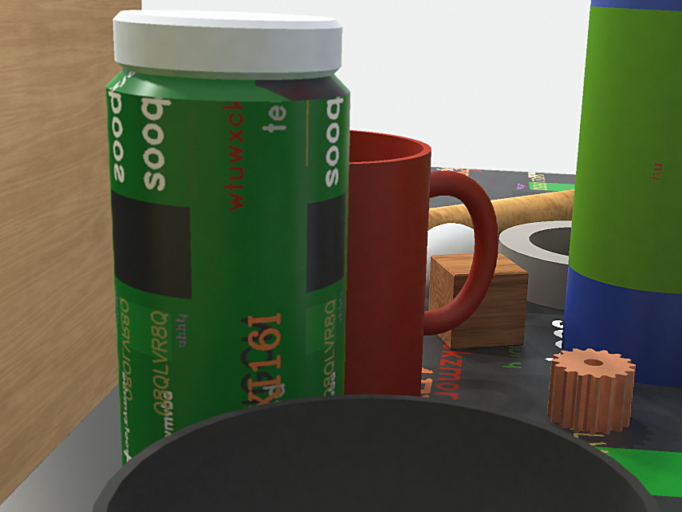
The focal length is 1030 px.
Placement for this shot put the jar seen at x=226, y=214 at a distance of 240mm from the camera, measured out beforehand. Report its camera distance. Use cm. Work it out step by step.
Depth = 24.0 cm (given)
Answer: 24.0 cm
